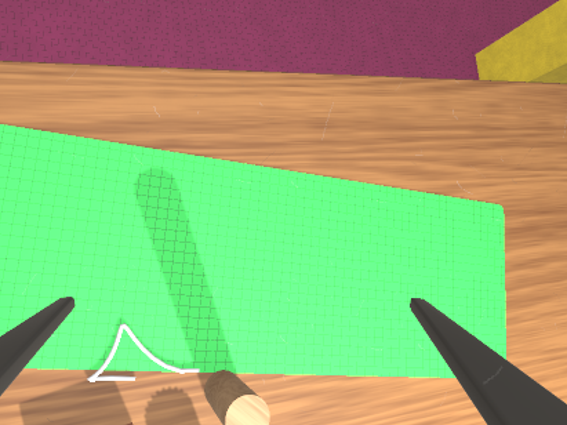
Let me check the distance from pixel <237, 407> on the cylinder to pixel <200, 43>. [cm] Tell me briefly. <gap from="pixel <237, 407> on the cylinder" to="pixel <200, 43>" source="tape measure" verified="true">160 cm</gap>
Straight-line distance, pixel <237, 407> on the cylinder to pixel <200, 43>: 160 cm.
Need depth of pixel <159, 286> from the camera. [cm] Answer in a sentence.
Seen from the camera, pixel <159, 286> lies at a depth of 45 cm.
